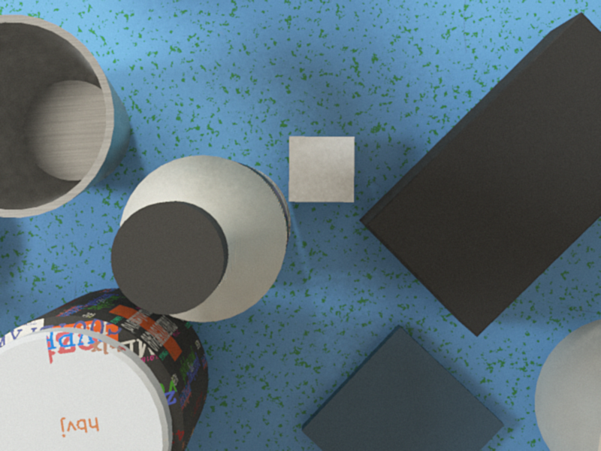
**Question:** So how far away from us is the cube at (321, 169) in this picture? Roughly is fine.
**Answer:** 46 centimetres

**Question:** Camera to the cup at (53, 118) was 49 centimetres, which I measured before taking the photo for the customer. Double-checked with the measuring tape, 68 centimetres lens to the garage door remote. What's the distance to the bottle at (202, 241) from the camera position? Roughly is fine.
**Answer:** 26 centimetres

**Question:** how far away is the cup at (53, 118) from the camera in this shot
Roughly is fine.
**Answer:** 49 centimetres

